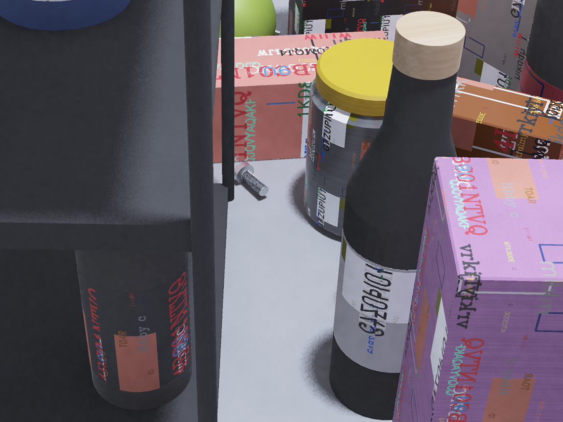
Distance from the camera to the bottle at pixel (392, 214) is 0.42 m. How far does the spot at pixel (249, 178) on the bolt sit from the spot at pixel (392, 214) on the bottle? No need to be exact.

0.22 m

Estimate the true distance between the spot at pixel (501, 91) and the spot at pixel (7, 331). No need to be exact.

0.27 m

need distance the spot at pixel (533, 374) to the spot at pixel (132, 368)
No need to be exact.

0.2 m

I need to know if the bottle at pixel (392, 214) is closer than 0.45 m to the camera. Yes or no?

Yes

